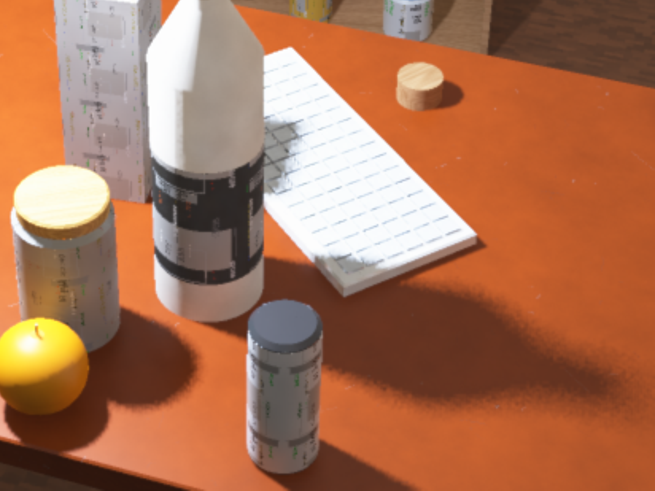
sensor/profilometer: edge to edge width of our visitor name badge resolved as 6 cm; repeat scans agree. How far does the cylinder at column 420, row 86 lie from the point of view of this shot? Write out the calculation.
Physical size ≈ 3.8 cm
Endpoints: (398, 85), (441, 88)
Size in pixels = √((441 - 398)² + (88 - 85)²) = 43 px
Focal length ≈ 2050 px
Depth = focal length · physical size / size in pixels = 2050 · 3.8 / 43 = 181.2 cm
